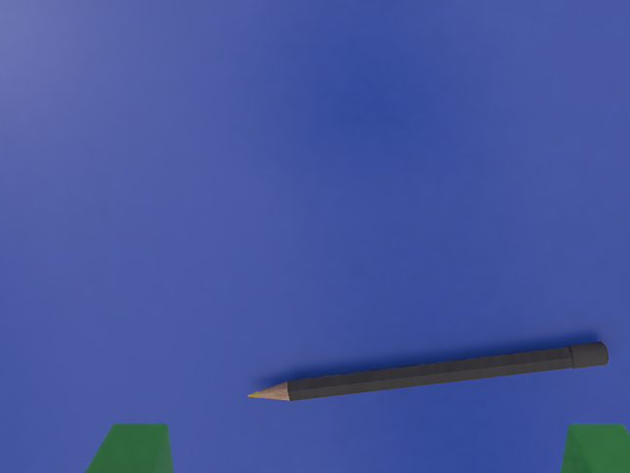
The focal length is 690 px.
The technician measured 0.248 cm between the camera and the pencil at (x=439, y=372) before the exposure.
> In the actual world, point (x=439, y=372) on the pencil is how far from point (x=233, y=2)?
About 0.144 metres.
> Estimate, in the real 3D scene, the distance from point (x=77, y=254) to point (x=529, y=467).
About 0.192 metres.
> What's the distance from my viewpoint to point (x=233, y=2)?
About 0.211 metres.
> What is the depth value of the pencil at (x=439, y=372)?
It looks closer to 0.248 metres, so I'd double-check that 0.248 cm.
